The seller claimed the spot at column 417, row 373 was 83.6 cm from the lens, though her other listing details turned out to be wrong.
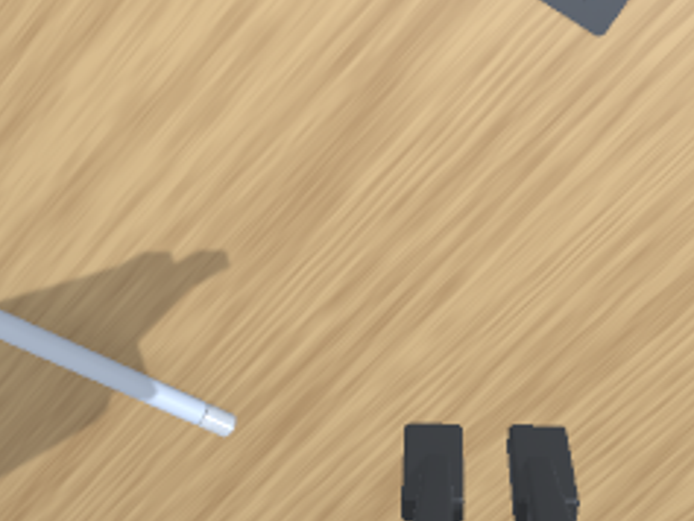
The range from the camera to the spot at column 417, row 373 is 32.1 cm.
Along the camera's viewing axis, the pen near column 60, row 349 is 29.5 cm out.
